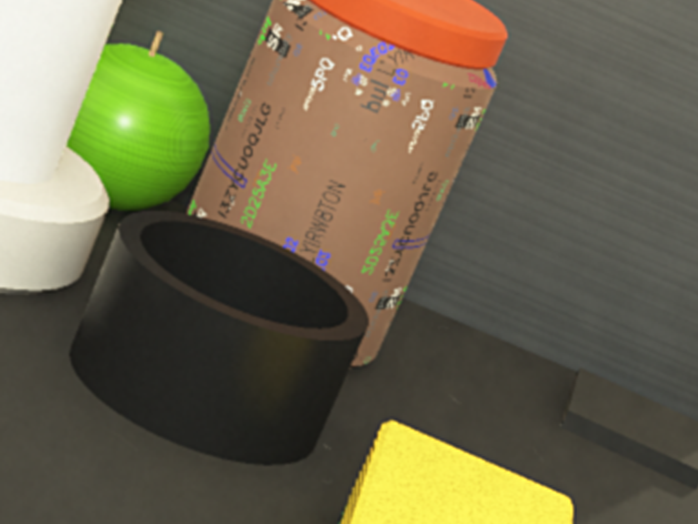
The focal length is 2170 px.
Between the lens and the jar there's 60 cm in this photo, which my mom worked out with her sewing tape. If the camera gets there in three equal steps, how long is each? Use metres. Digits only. 0.2
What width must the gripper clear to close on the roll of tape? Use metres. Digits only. 0.068
